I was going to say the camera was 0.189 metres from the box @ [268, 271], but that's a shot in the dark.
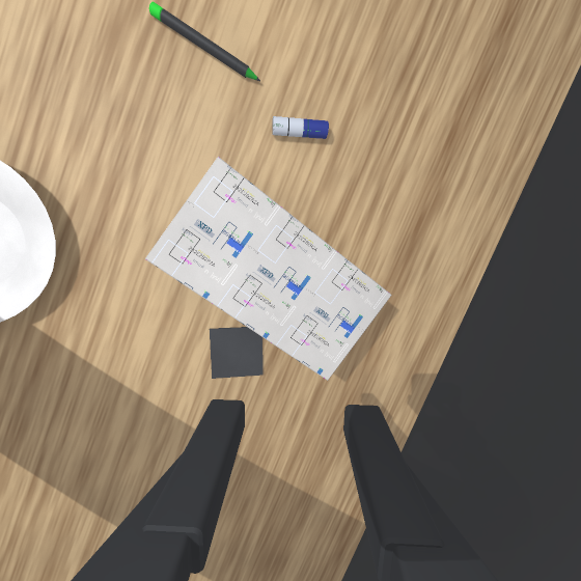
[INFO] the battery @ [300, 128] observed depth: 0.231 metres
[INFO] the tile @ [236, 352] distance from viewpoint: 0.262 metres
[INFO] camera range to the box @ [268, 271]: 0.205 metres
